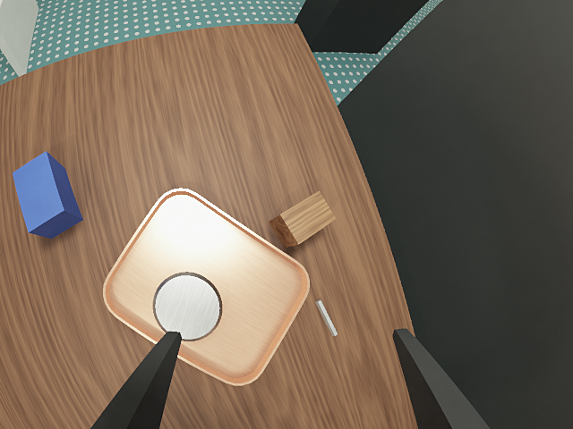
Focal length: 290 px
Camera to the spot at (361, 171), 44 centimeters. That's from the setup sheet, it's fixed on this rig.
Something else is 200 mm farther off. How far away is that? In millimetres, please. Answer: 640 mm.
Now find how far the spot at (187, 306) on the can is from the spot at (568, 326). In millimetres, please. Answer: 750 mm.
